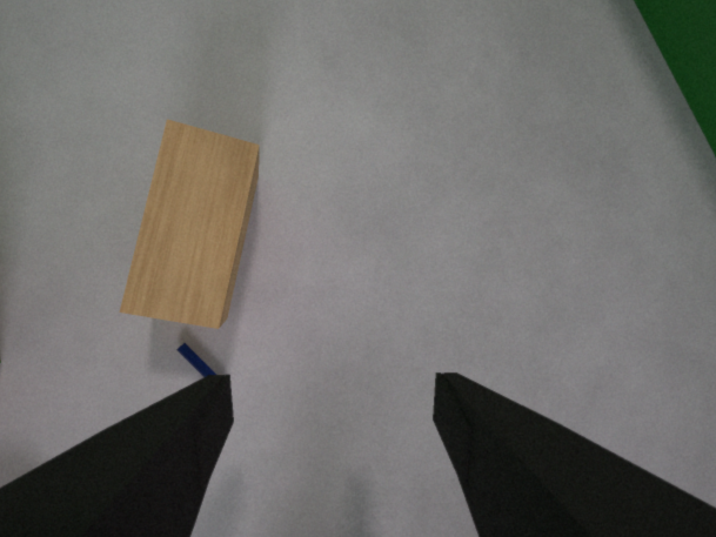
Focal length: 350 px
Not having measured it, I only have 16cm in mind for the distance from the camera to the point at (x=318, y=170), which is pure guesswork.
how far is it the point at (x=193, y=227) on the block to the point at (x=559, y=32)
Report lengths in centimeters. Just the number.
29.6
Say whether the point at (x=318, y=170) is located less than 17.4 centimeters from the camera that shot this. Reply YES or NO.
NO
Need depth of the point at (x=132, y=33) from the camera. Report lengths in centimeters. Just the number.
18.6
